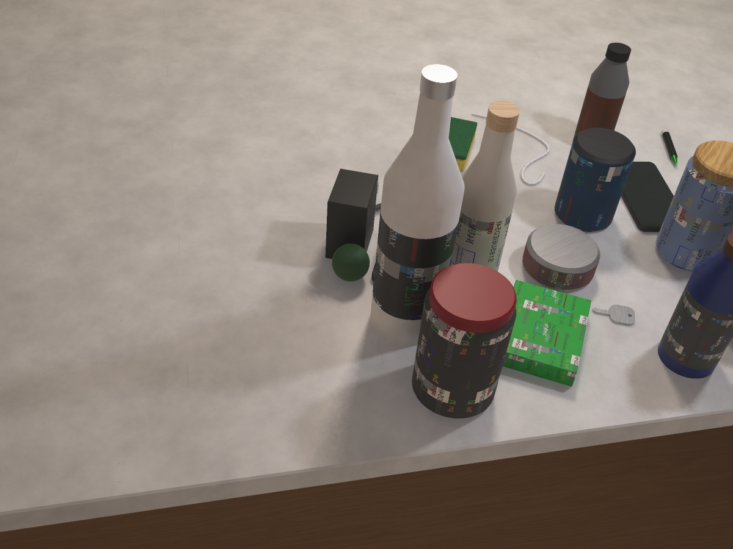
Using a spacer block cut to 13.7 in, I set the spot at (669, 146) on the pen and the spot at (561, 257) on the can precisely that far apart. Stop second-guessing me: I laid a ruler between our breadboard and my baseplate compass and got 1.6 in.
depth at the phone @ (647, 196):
42.1 in
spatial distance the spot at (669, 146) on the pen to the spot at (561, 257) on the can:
13.7 in
